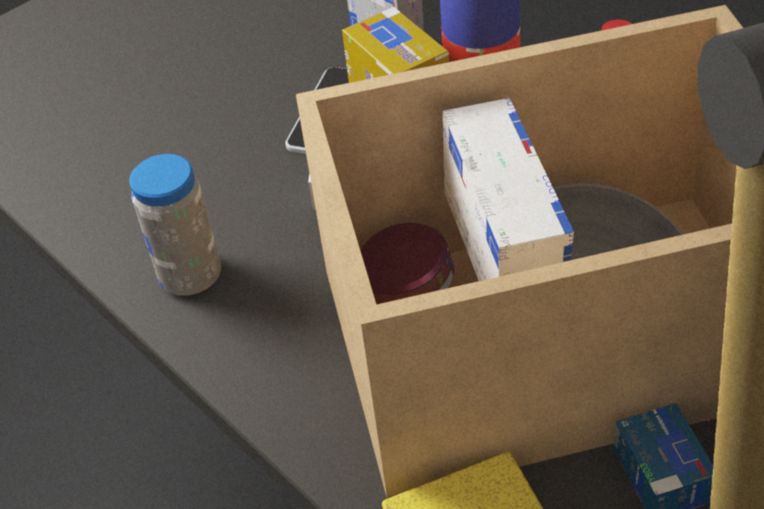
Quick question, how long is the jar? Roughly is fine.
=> 14 cm
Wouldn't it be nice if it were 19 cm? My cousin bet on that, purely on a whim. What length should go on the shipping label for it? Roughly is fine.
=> 14 cm
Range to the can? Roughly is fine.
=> 104 cm
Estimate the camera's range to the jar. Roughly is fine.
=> 107 cm
